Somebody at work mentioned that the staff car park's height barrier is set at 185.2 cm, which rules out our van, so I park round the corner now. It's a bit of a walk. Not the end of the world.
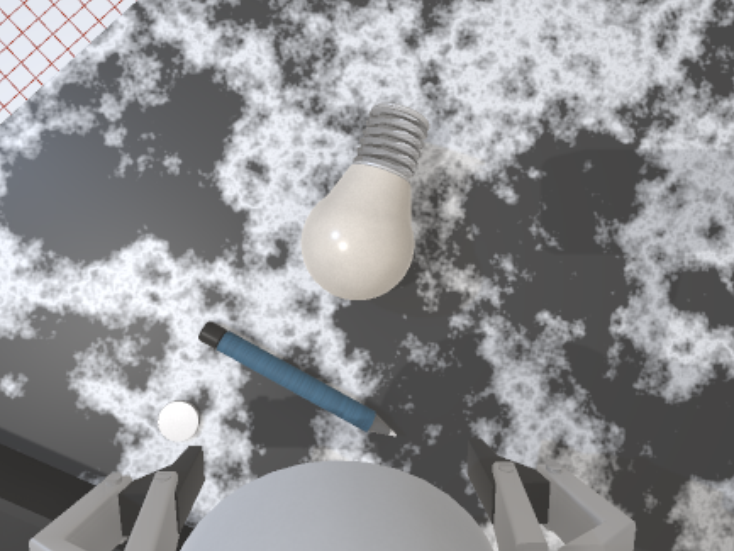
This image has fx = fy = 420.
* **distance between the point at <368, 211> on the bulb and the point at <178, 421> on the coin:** 12.7 cm
